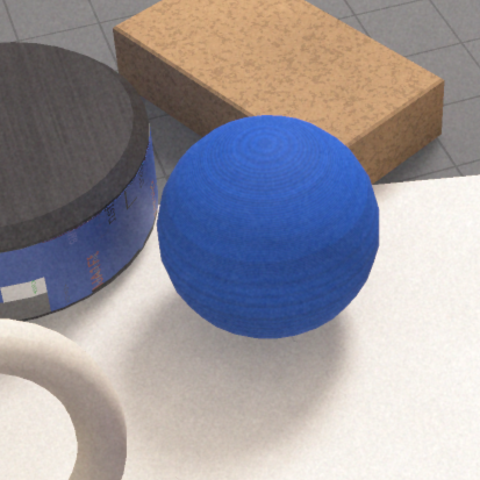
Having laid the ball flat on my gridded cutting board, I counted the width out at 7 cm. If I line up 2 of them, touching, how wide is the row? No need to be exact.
That comes to 14 cm.

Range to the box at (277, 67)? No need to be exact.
Depth: 54 cm.

